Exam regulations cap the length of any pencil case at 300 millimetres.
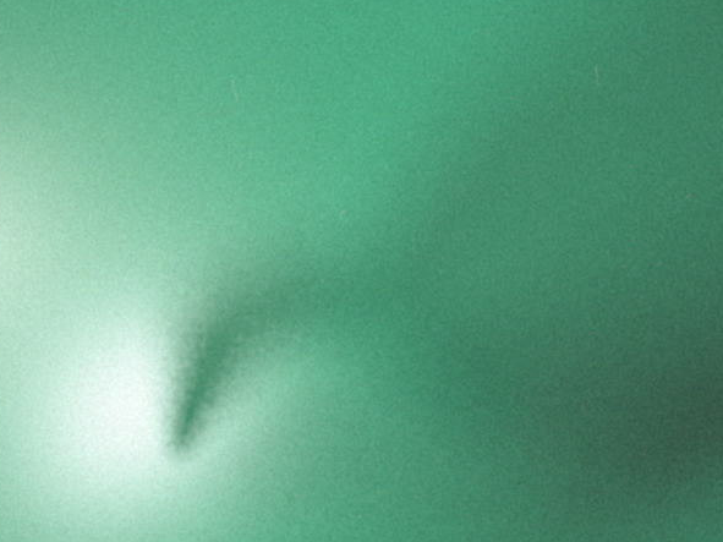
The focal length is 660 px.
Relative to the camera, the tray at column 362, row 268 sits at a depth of 180 millimetres.
